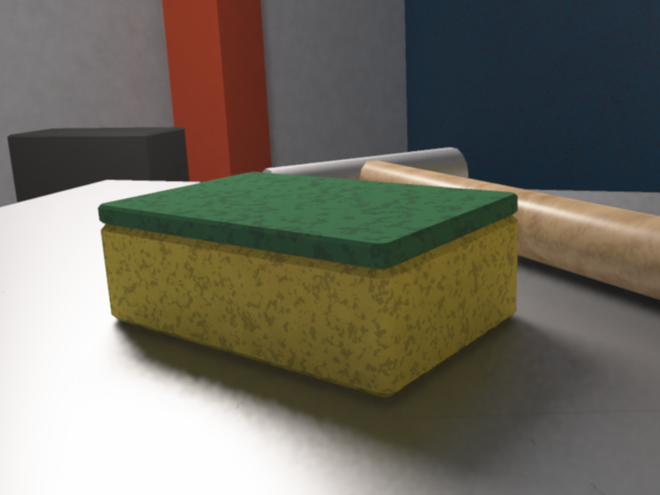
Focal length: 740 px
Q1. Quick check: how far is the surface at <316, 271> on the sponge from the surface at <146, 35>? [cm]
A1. about 296.4 cm

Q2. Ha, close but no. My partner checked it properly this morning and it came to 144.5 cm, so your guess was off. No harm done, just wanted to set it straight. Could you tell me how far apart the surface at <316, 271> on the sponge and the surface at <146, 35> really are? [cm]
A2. 144.5 cm

